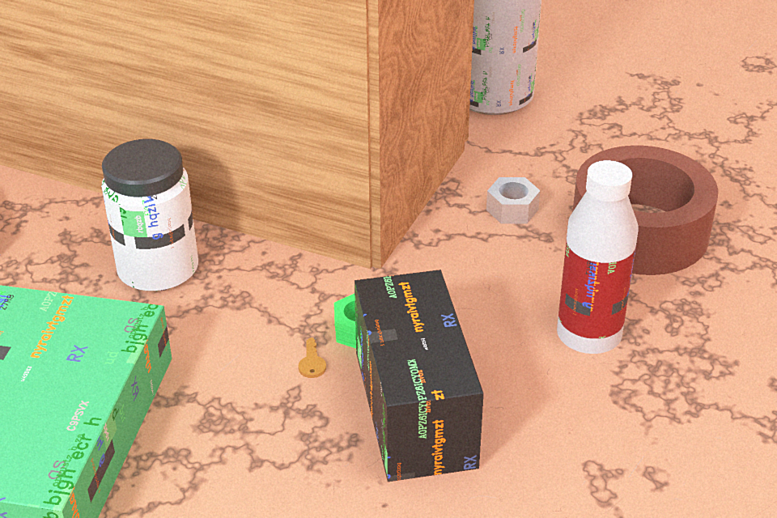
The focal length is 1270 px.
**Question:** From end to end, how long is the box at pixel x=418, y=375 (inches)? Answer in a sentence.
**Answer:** I make the box at pixel x=418, y=375 about 5.6 in.

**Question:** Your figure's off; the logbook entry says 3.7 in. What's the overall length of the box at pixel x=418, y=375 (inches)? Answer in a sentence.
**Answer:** It's 3.7 in.

